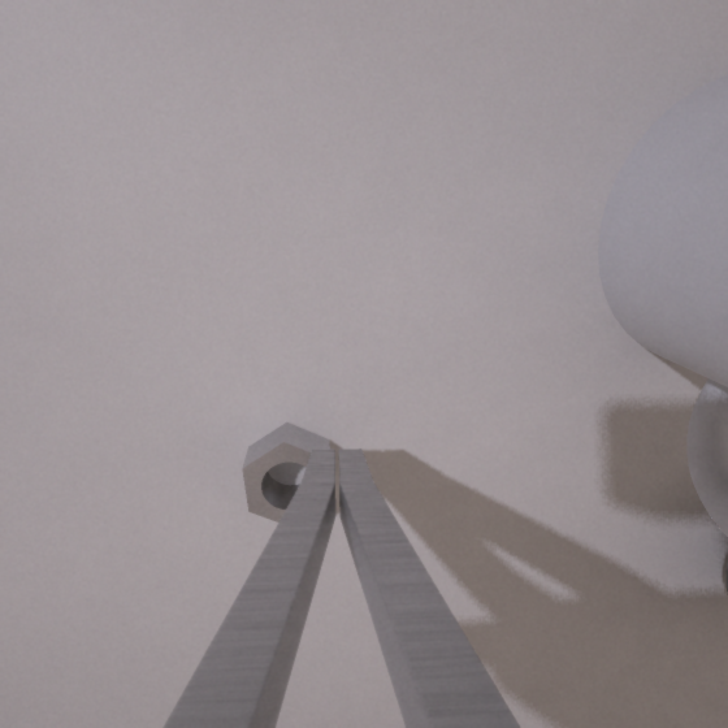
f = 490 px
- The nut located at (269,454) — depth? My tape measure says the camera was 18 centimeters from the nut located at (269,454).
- 18 centimeters.
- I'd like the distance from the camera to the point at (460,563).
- 22.6 centimeters.
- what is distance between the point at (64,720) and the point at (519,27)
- 35 centimeters.
